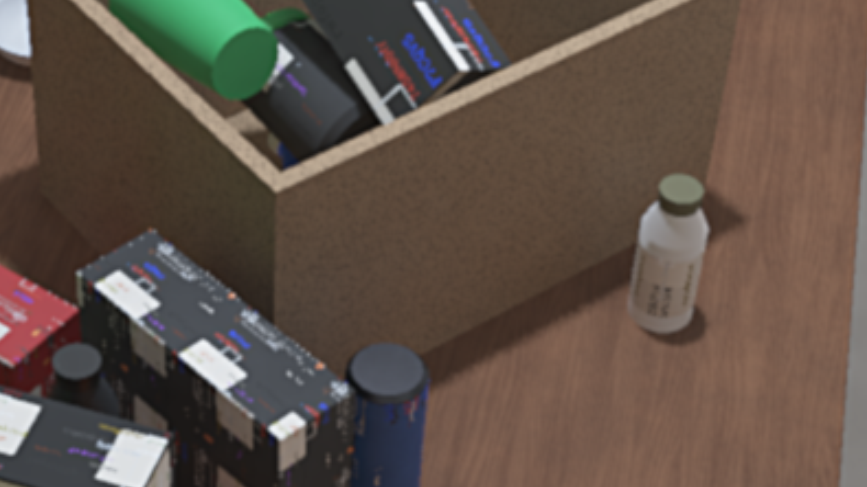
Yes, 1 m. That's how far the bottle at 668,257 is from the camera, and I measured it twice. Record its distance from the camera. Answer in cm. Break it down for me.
Distance ≈ 100.0 cm (as stated)
There's nothing to calculate: the depth is 100.0 cm.
